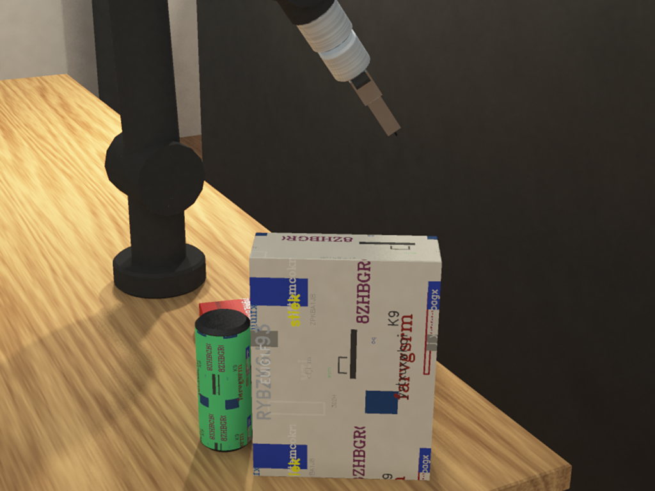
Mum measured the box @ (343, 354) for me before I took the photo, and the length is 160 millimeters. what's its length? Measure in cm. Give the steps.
True size ≈ 16.0 cm (as stated)
There's nothing to calculate: the length is 16.0 cm.
